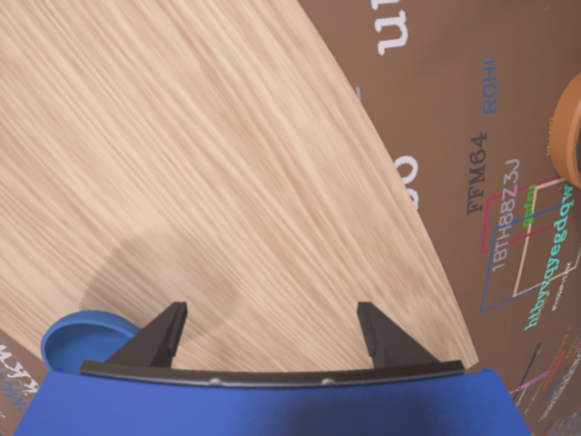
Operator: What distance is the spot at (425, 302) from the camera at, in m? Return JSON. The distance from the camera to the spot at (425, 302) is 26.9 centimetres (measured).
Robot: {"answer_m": 0.269}
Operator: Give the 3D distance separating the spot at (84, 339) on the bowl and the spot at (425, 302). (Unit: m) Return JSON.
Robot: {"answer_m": 0.247}
